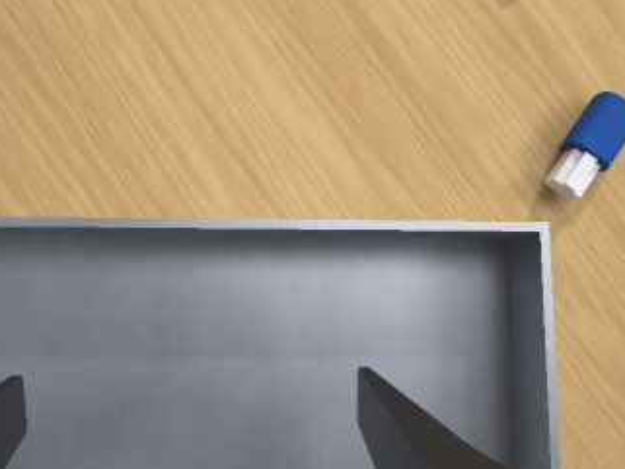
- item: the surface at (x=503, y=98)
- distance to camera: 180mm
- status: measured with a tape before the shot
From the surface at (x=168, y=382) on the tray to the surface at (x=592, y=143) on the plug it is 135mm.
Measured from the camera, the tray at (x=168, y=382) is 152mm away.
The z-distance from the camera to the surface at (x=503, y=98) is 180mm.
